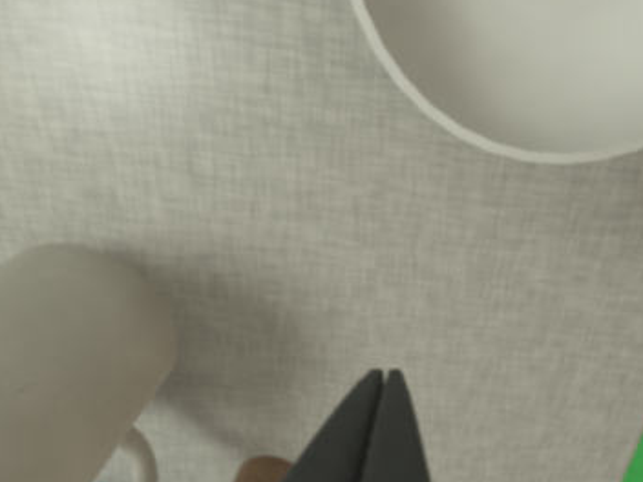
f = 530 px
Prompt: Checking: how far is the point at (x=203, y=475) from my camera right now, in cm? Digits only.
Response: 28.5

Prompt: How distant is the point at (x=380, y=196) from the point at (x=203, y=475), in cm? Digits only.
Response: 18.4

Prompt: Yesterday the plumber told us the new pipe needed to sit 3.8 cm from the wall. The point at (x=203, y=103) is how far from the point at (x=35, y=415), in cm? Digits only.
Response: 11.3

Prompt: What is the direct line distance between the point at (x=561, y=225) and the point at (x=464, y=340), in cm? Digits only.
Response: 6.5

